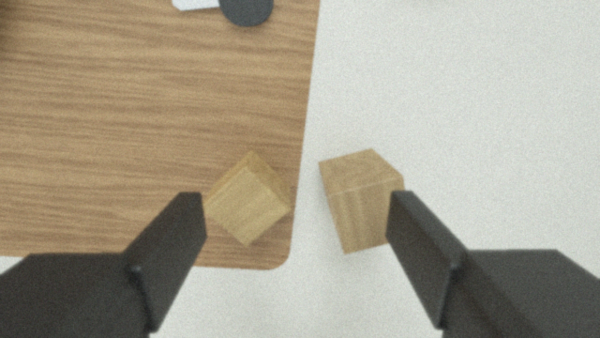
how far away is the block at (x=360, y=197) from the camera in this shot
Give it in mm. approx. 121 mm
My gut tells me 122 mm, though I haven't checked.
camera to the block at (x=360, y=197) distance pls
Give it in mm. approx. 121 mm
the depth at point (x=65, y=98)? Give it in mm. approx. 142 mm
